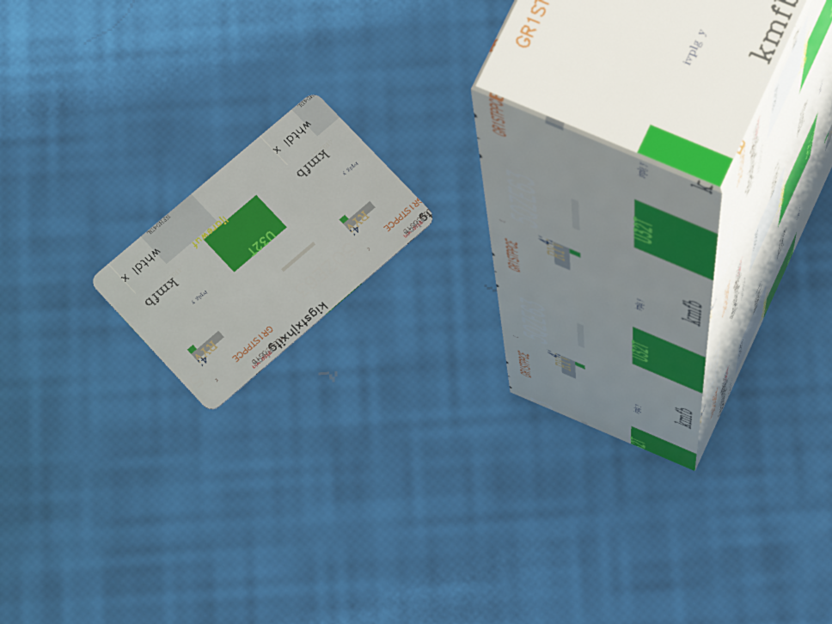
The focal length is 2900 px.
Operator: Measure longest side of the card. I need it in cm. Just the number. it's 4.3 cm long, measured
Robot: 4.3
